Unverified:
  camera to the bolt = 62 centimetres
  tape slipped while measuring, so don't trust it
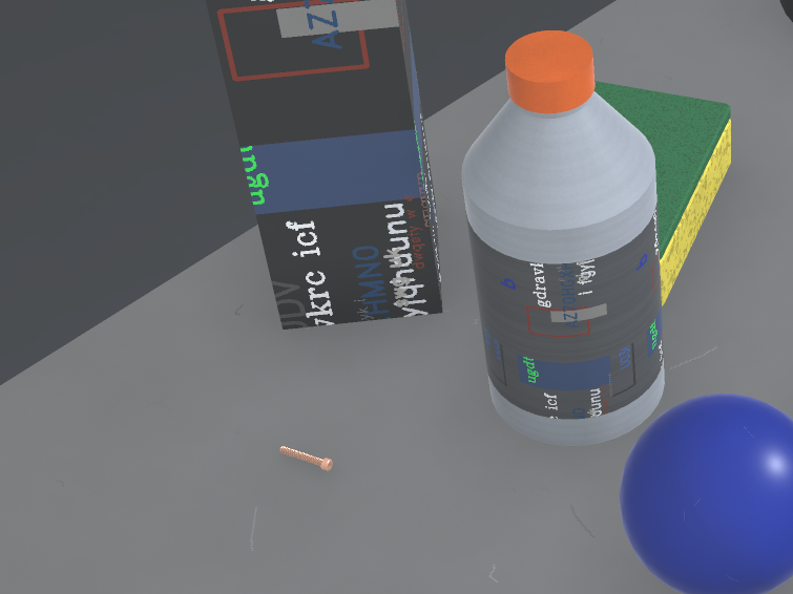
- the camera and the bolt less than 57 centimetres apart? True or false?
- false
